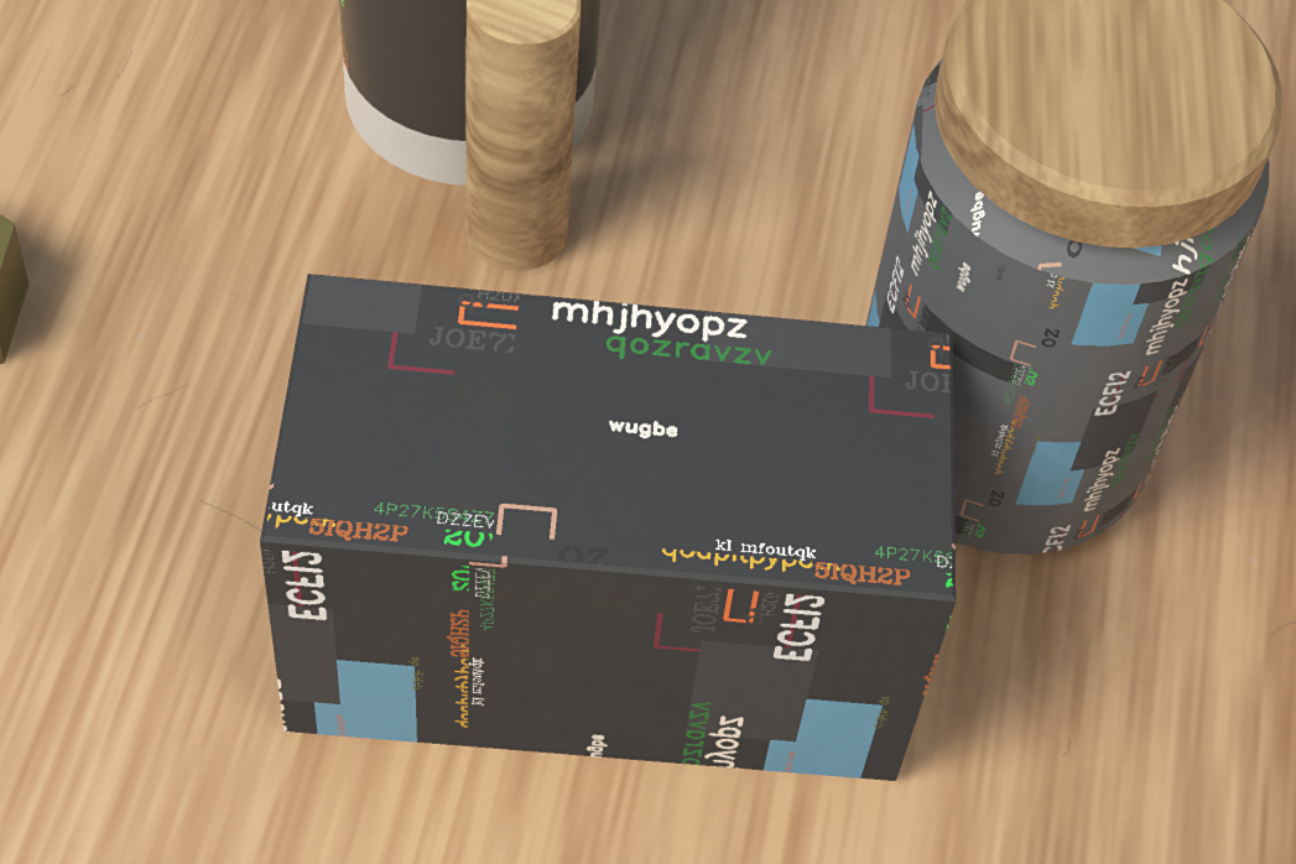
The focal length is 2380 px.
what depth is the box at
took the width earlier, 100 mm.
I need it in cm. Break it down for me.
True size ≈ 10.0 cm, as given
Endpoints: (267, 499), (955, 564)
Size in pixels = √((955 - 267)² + (564 - 499)²) = 691 px
Depth = focal length · true size / size in pixels = 2380 · 10.0 / 691 = 34.4 cm
